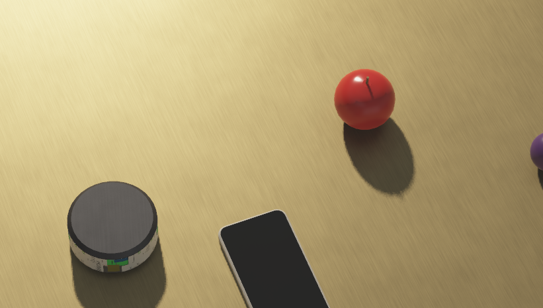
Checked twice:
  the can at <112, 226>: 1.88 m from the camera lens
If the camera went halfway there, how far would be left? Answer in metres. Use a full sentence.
Going by the figure you gave, it's 0.94 m.
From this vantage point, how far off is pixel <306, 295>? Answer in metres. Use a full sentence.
The distance between the lens and pixel <306, 295> is 1.88 m.
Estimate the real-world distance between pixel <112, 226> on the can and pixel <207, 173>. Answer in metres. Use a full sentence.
The Euclidean distance from pixel <112, 226> on the can to pixel <207, 173> measures 0.14 m.
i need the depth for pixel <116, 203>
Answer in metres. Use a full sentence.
The depth of pixel <116, 203> is 1.9 m.
